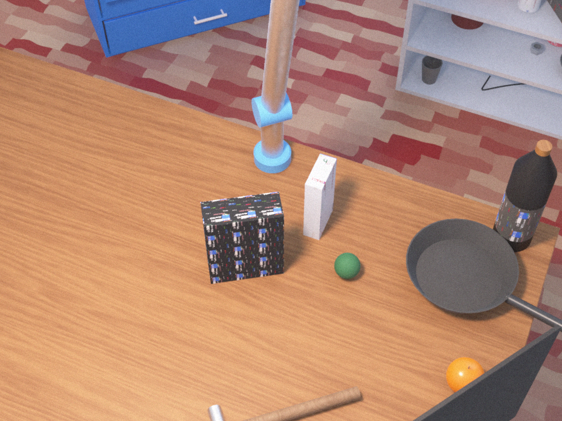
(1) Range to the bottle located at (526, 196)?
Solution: 180 centimeters
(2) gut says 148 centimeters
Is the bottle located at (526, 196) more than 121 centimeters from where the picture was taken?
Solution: Yep
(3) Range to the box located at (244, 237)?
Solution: 179 centimeters
